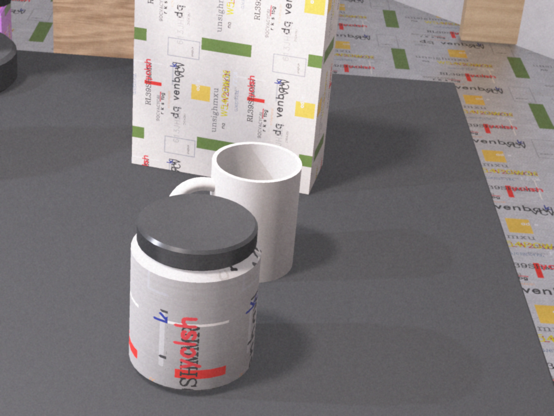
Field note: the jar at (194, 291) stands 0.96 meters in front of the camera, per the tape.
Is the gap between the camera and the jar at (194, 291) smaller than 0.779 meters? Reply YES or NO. NO.
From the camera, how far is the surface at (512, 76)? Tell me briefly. It's 4.424 meters away.
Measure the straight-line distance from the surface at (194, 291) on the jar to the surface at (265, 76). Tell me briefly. It comes to 0.411 meters.
